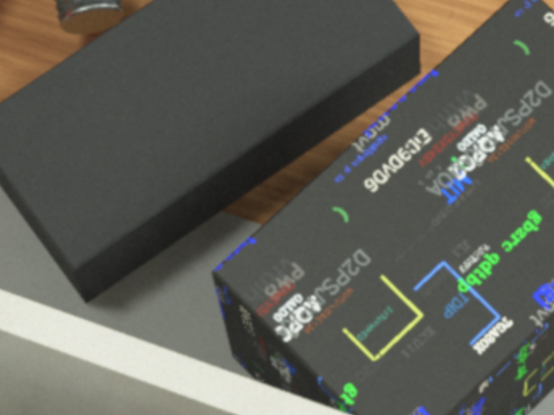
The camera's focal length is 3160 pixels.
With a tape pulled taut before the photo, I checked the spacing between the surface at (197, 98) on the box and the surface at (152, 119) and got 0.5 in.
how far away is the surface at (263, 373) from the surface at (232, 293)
about 2.3 in
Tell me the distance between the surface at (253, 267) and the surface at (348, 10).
about 3.8 in
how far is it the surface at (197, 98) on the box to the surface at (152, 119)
0.5 in
